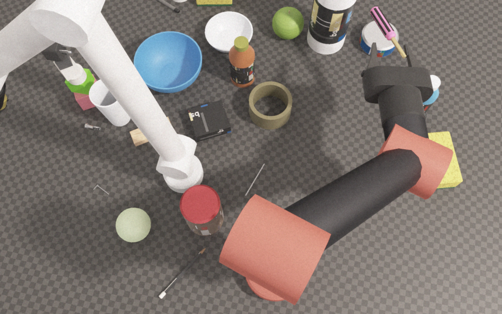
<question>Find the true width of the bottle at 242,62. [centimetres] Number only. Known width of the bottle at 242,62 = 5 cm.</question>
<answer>5</answer>
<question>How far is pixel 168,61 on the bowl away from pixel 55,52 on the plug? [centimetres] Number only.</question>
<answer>27</answer>
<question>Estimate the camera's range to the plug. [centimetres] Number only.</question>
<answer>81</answer>
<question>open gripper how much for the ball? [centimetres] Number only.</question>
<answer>6</answer>
